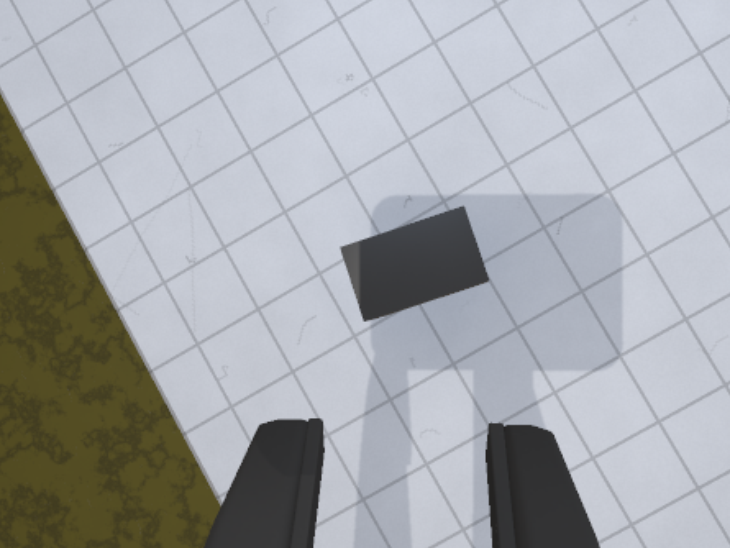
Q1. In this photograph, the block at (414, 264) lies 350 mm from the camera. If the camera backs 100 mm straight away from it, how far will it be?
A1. Going by the figure you gave, it's 450 mm.

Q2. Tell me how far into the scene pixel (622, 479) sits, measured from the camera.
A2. The distance between the lens and pixel (622, 479) is 385 mm.

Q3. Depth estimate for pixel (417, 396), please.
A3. The camera sees pixel (417, 396) at a depth of 398 mm.

